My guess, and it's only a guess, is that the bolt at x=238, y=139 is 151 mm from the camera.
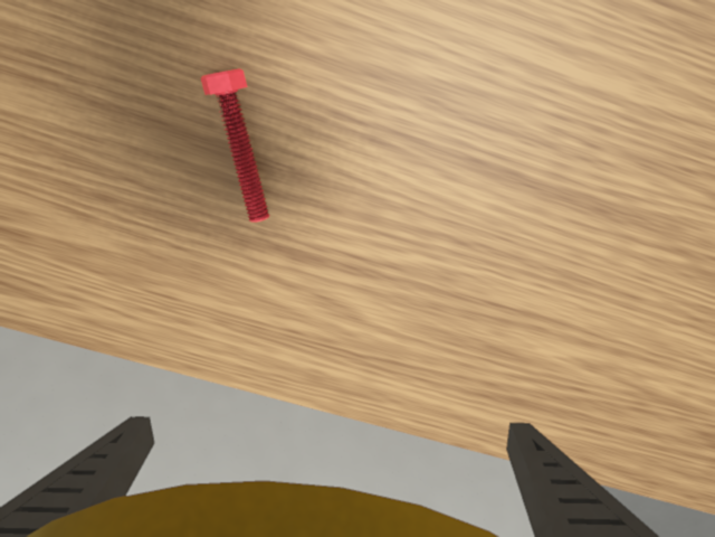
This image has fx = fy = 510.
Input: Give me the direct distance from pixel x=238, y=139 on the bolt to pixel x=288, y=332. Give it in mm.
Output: The straight-line distance between pixel x=238, y=139 on the bolt and pixel x=288, y=332 is 163 mm.
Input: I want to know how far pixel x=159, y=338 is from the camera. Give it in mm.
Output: The camera depth at pixel x=159, y=338 is 425 mm.
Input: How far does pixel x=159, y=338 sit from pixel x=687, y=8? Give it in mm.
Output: The segment joining pixel x=687, y=8 and pixel x=159, y=338 has a length of 449 mm.
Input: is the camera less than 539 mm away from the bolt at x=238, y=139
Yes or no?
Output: yes
